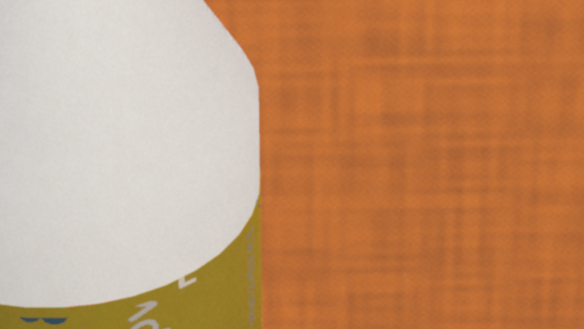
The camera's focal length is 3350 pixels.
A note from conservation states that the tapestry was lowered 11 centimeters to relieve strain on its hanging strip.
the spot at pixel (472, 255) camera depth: 94 centimeters
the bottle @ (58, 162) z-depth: 50 centimeters
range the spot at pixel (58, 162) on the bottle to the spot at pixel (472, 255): 45 centimeters
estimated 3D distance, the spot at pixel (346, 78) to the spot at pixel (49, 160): 41 centimeters
